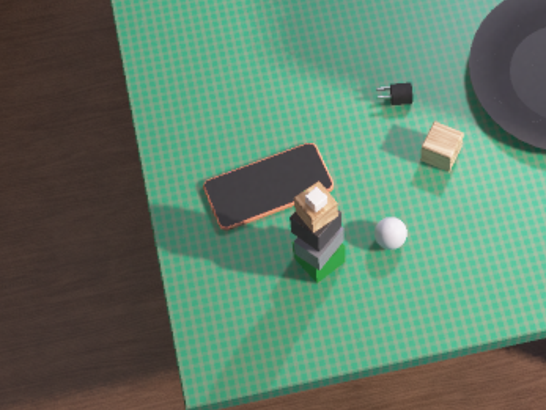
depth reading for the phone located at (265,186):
1.84m.
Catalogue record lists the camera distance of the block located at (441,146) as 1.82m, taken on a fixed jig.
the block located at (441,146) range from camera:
1.82m.
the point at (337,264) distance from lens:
1.79m.
